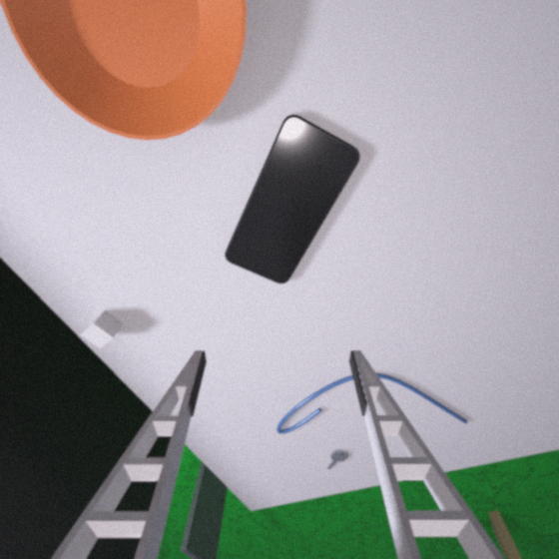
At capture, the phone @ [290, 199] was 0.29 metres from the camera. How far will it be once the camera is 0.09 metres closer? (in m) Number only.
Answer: 0.2
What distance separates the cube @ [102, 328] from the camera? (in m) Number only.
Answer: 0.352
